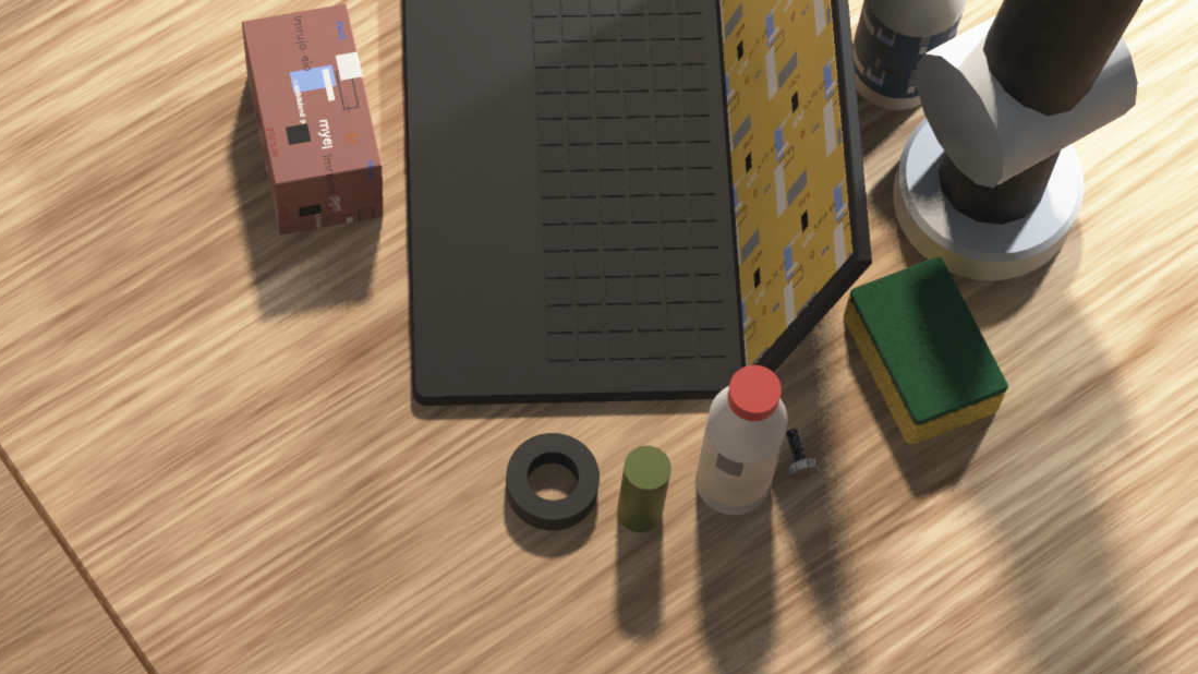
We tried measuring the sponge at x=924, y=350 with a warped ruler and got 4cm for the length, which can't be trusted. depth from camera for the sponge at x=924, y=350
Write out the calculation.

Physical span ~ 10.4 cm
Edge pixels: (888, 275), (962, 425)
Span in the image = sqrt((962 - 888)**2 + (425 - 275)**2) = 167 px
Focal length ~ 3100 px
Distance from the camera = focal length * physical span / span in the image = 3100 * 10.4 / 167 = 193.1 cm
